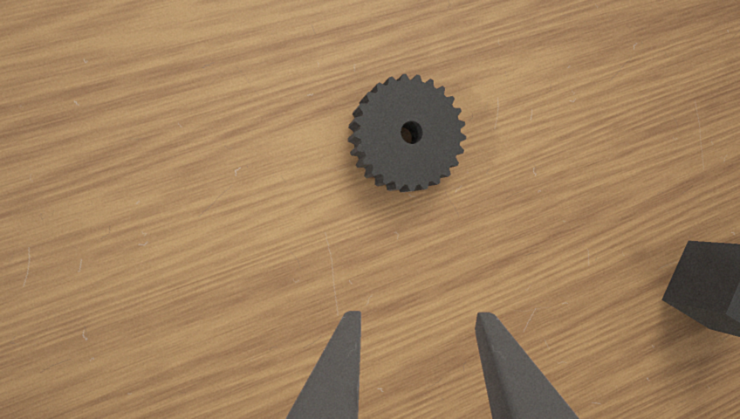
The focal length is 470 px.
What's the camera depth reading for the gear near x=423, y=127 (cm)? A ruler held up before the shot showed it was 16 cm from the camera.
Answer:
16 cm
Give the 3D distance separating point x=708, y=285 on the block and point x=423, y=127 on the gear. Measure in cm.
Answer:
13 cm
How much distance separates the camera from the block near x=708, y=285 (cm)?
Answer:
18 cm
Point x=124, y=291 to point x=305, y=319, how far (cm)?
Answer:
6 cm
